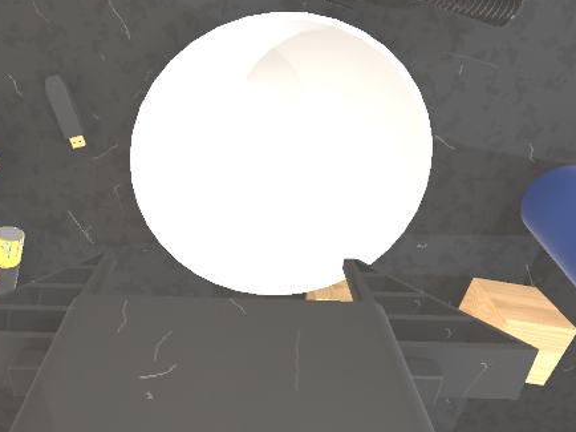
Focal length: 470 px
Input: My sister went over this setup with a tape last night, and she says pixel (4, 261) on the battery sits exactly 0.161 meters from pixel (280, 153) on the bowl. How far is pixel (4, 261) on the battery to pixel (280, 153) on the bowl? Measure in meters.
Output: 0.161 meters
